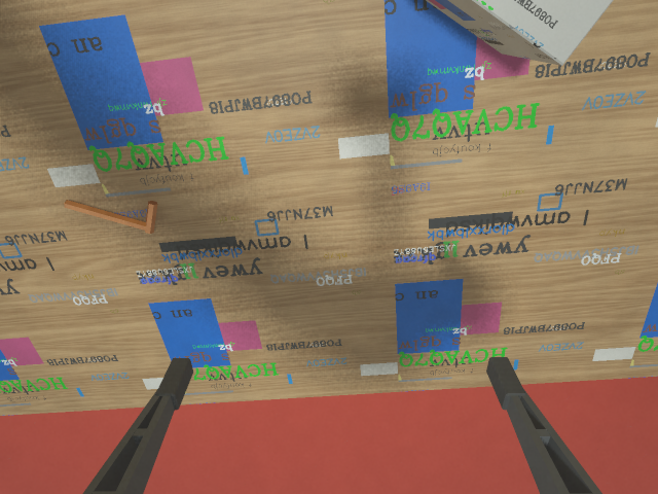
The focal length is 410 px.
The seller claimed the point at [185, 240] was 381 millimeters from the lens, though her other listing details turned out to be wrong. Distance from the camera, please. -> Roughly 312 millimeters from the viewpoint.
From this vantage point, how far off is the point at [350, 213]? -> The point at [350, 213] sits about 298 millimeters away.
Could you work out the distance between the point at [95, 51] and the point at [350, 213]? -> roughly 190 millimeters
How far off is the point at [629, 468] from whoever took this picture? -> 1437 millimeters, roughly.
